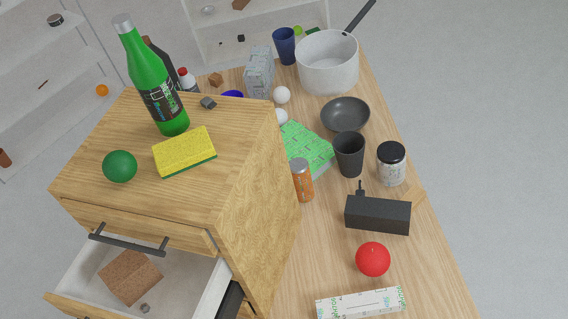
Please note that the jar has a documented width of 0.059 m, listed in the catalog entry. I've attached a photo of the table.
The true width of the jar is 0.059 m.
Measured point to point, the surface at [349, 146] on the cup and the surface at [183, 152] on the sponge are 0.459 m apart.
